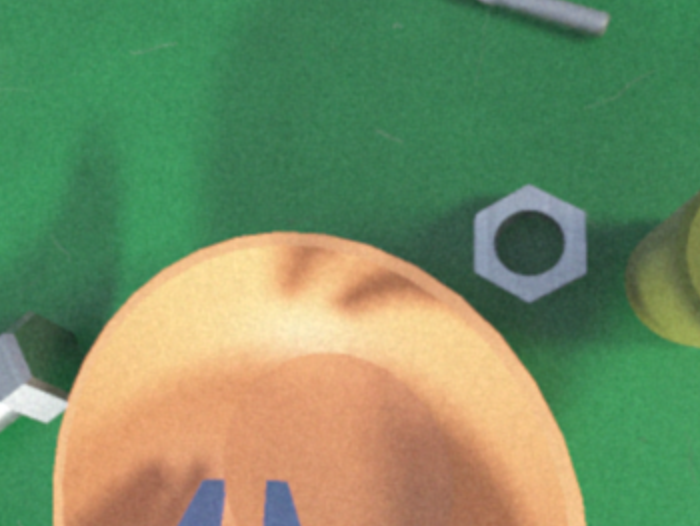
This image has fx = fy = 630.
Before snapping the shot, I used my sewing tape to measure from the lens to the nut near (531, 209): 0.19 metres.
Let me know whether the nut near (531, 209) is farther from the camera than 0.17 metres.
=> Yes.
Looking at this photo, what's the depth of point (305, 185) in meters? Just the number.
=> 0.23
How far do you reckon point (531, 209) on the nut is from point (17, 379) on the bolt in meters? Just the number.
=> 0.18
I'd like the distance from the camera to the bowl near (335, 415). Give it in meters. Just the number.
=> 0.21
